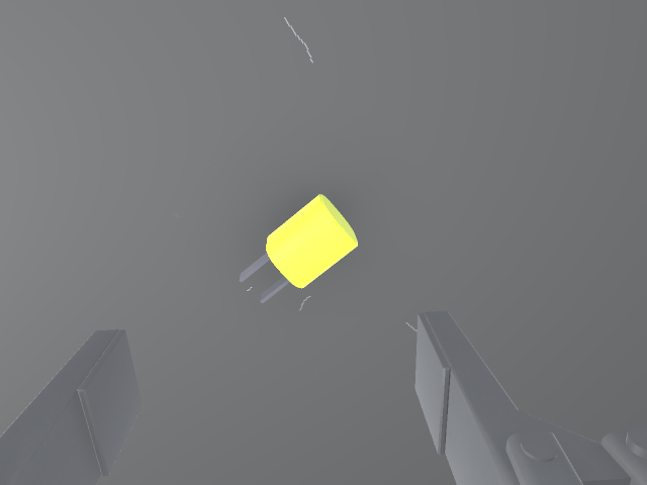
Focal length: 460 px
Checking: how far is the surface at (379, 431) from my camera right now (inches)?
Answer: 9.3 in
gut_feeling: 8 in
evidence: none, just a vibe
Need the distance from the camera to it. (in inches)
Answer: 9.3 in
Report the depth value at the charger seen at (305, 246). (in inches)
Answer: 6.7 in
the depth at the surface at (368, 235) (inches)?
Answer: 7.8 in
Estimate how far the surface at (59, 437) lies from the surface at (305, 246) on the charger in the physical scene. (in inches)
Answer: 4.1 in
